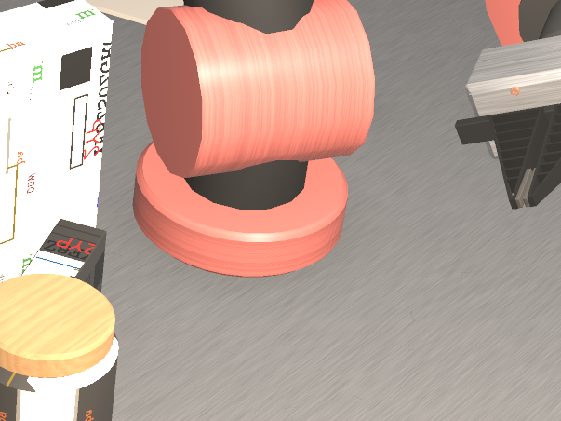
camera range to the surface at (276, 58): 44.6 inches.
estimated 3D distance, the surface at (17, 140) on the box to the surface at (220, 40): 5.8 inches.
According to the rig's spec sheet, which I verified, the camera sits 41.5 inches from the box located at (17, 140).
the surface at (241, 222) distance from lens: 46.4 inches.
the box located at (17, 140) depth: 41.5 inches.
